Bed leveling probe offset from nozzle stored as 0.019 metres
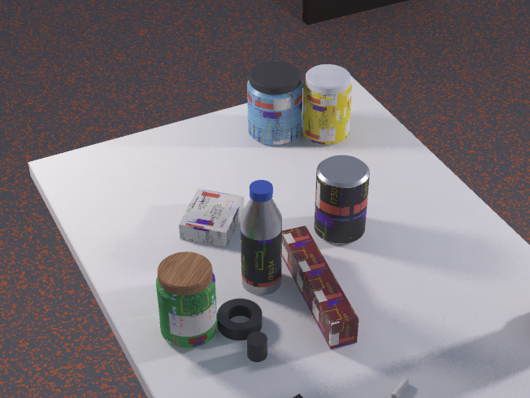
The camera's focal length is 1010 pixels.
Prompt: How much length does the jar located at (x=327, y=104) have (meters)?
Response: 0.13 metres

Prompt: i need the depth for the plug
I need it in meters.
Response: 1.23 metres

